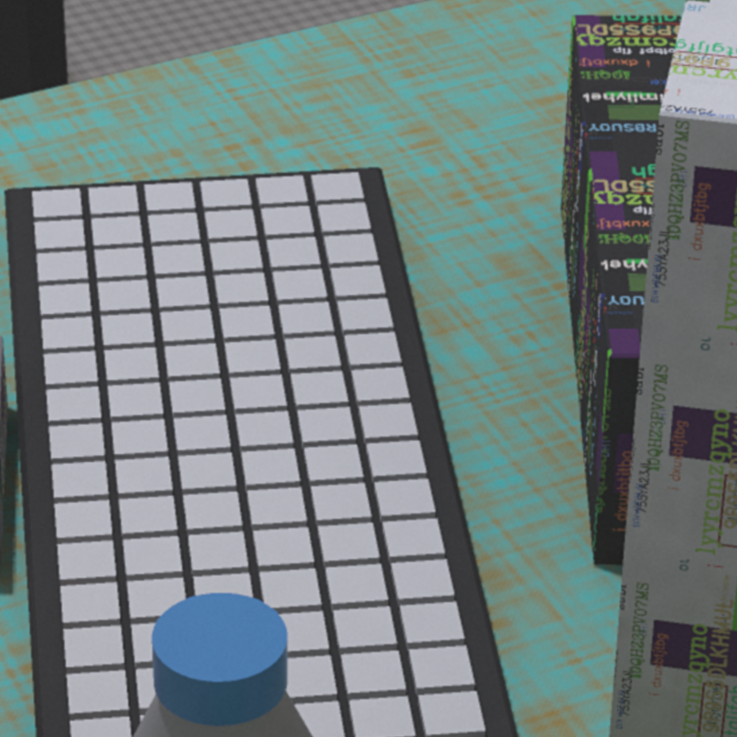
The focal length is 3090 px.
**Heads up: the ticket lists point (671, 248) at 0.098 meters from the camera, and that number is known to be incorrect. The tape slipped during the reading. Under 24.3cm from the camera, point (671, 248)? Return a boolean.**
false

